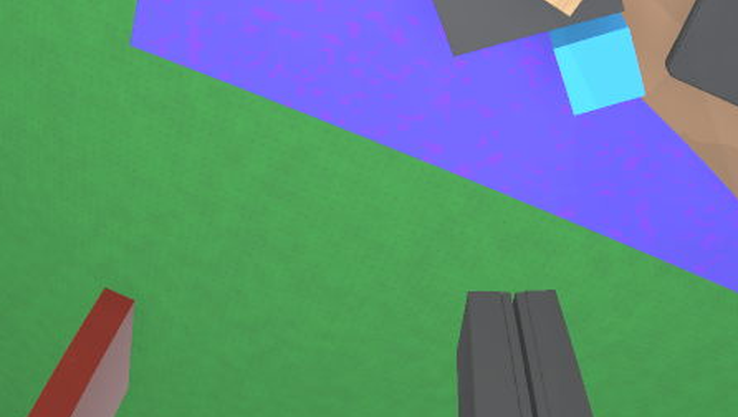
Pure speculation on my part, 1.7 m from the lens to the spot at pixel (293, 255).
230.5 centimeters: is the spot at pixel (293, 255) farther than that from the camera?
No.

